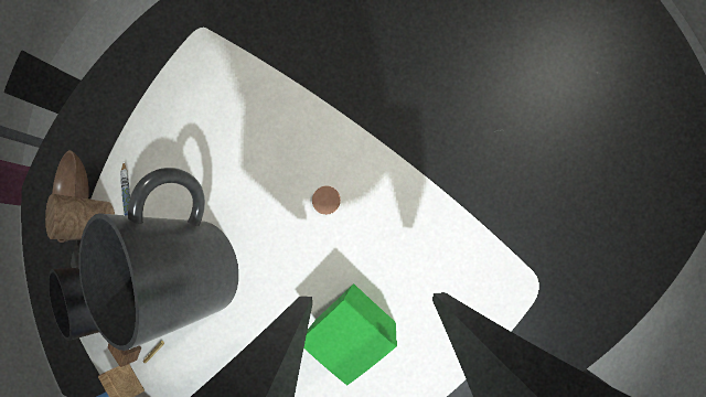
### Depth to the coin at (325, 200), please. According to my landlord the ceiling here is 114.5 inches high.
7.1 inches

